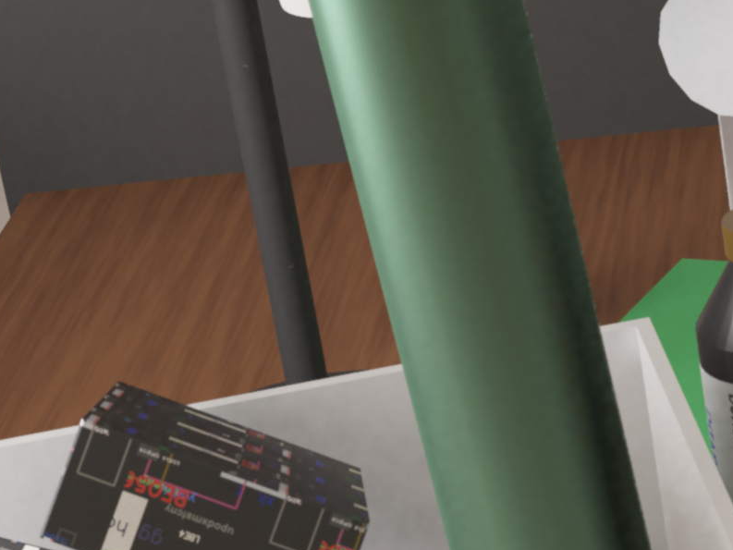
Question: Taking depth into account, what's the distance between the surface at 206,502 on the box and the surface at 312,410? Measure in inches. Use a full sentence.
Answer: Measured in 3D, the distance from the surface at 206,502 on the box to the surface at 312,410 is 8.1 inches.

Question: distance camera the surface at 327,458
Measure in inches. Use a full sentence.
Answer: The camera depth at the surface at 327,458 is 44 inches.

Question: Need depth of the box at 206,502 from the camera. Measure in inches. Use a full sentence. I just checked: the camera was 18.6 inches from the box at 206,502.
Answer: The box at 206,502 sits 18.6 inches from the camera.

